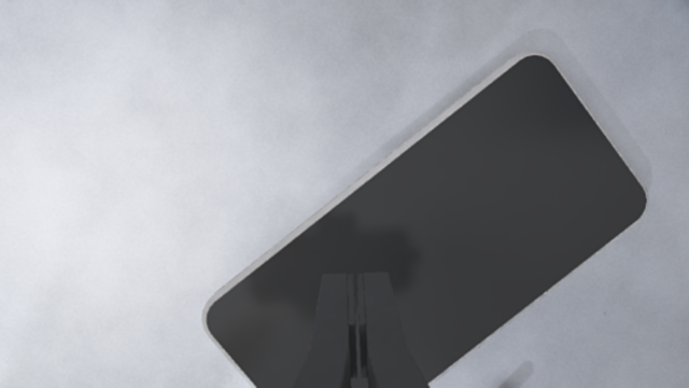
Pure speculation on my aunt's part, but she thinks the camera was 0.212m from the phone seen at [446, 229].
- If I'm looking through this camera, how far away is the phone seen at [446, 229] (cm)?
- 19.1 centimeters.
